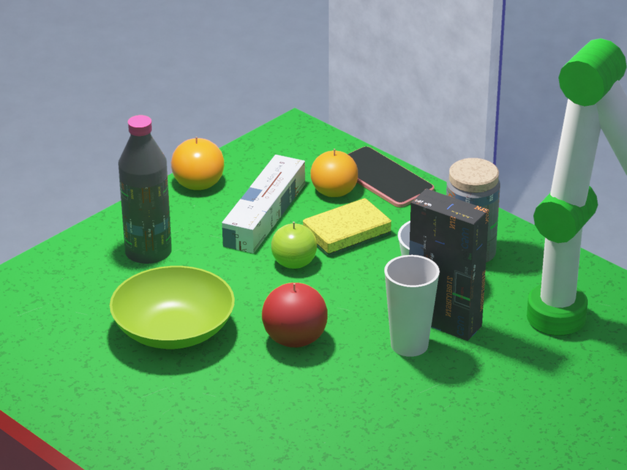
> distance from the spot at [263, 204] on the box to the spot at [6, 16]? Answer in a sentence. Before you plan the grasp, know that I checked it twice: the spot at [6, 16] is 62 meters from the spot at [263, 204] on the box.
62 meters can't be right. It looks like about 2.66 meters.
